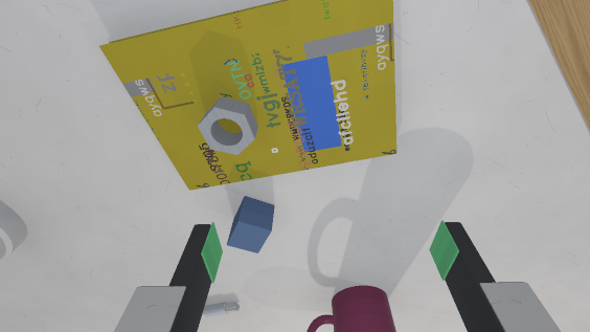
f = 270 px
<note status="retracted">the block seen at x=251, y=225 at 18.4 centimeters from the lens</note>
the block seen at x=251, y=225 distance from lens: 23 centimeters
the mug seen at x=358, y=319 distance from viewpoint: 31 centimeters
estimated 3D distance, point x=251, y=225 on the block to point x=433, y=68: 18.1 centimeters
